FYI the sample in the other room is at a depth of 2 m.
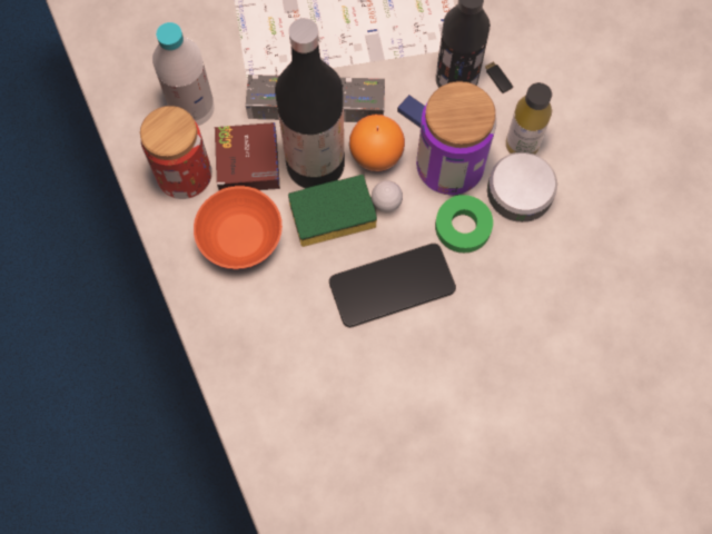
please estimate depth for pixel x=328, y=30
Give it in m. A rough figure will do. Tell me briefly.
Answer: Looks like 1.34 m.
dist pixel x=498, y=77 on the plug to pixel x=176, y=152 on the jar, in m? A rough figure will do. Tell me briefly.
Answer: Estimated: 0.45 m.
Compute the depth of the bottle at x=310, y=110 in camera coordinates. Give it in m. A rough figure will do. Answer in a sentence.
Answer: Its depth is about 1.08 m.
